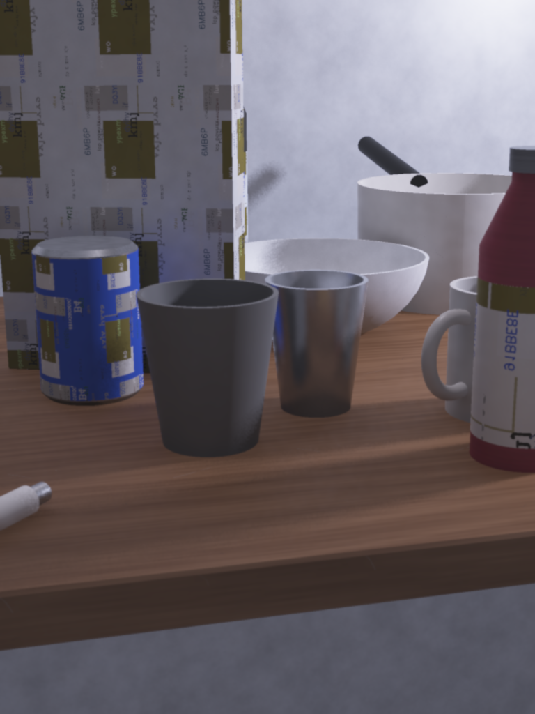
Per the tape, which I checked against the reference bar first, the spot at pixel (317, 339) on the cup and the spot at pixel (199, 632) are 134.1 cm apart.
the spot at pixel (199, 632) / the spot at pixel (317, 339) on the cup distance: 134.1 cm.
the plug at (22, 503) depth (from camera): 76 cm.
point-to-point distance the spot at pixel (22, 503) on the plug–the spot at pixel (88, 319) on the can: 28 cm.
